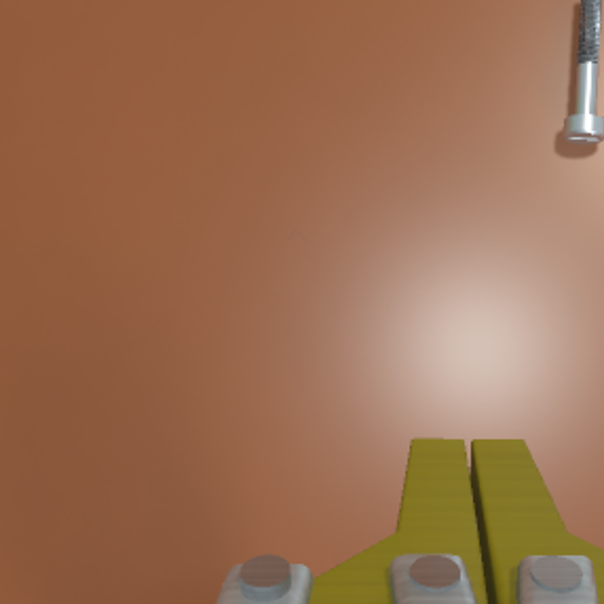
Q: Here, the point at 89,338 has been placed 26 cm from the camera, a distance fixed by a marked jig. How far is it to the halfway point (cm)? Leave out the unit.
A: 13
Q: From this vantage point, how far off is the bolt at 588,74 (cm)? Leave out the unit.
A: 24.1
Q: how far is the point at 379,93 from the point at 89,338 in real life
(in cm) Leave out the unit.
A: 10.1
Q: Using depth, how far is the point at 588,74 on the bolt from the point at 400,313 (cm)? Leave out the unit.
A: 8
